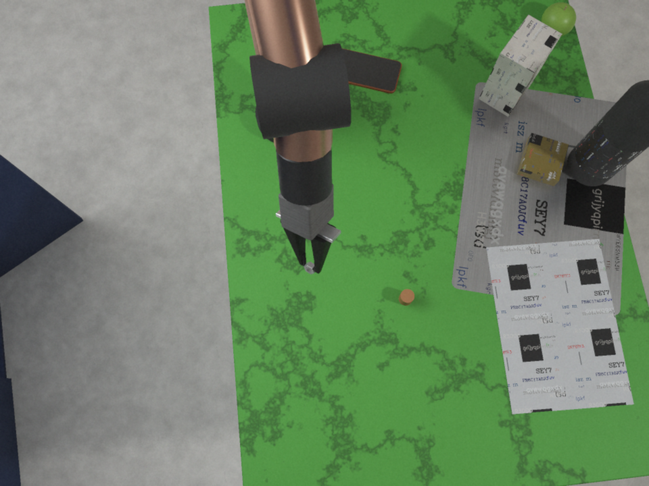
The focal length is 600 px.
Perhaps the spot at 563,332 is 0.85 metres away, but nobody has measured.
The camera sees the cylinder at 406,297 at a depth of 1.05 metres.
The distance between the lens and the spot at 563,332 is 1.07 metres.
